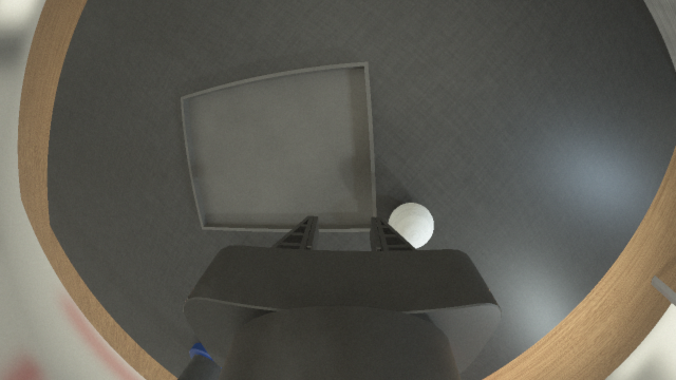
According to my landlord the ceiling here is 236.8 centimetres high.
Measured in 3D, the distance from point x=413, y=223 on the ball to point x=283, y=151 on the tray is 12.9 centimetres.
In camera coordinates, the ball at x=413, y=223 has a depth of 18.5 centimetres.
